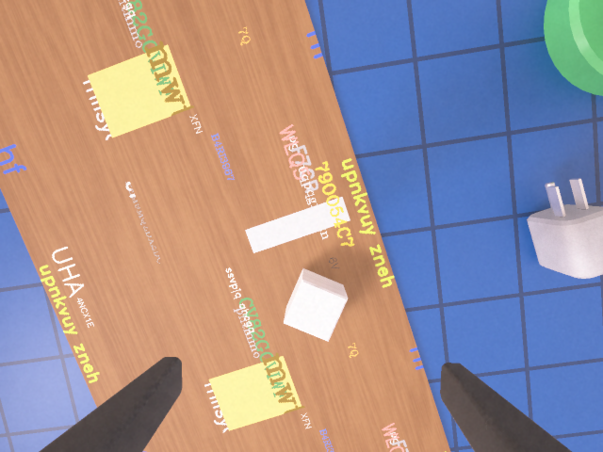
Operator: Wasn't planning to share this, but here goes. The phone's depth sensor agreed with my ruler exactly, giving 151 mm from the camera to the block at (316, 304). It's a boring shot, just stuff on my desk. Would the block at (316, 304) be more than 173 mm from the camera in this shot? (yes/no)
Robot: no
